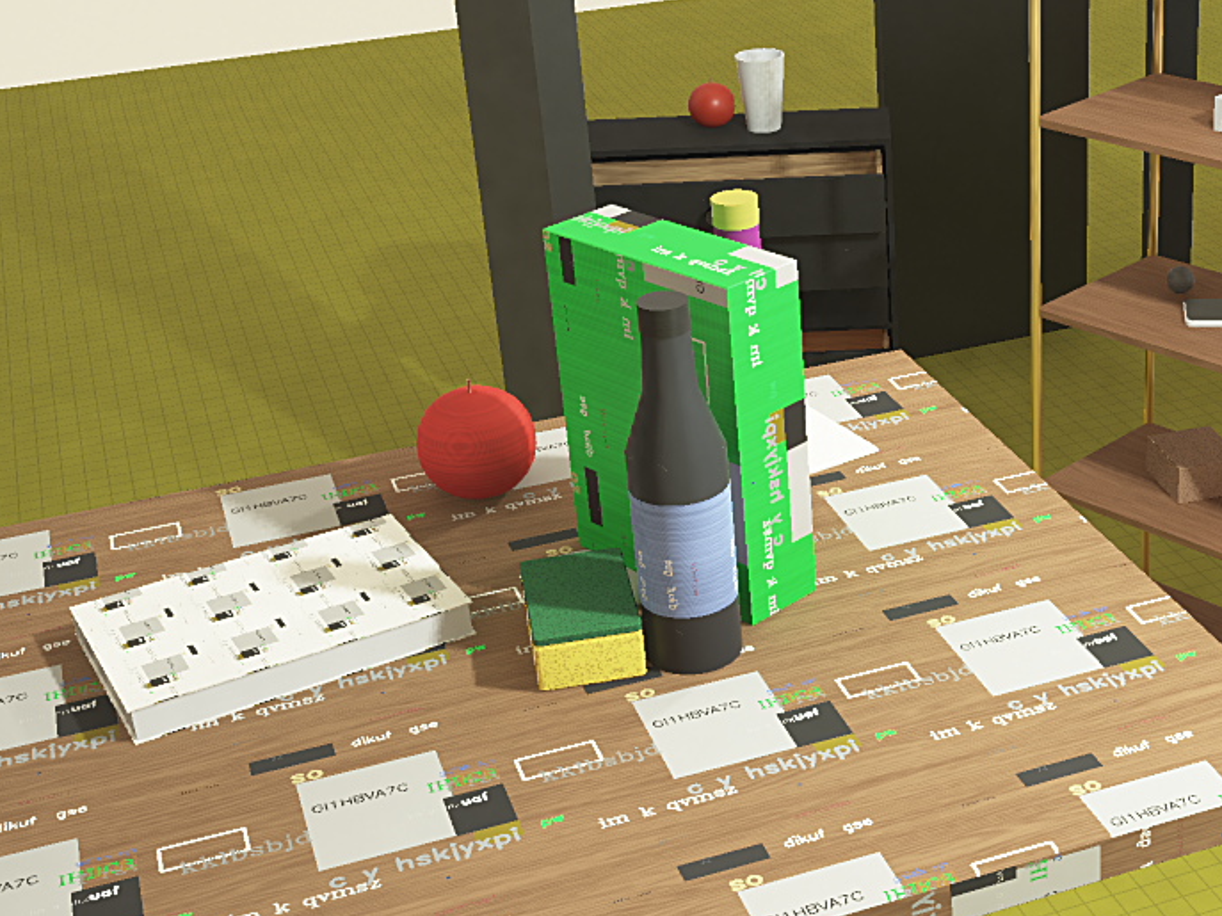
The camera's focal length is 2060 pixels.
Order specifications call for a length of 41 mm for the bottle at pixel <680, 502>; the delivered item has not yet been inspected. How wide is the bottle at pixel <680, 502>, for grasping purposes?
About 58 mm.
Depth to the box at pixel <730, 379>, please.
About 1216 mm.
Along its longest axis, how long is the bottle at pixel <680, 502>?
About 237 mm.
